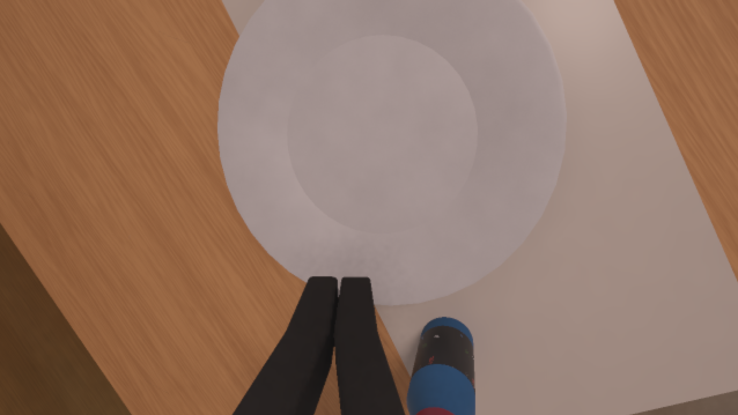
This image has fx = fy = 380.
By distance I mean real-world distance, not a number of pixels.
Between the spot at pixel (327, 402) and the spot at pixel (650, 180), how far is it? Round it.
About 12in
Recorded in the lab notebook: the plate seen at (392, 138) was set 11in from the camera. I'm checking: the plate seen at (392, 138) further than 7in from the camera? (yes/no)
Yes
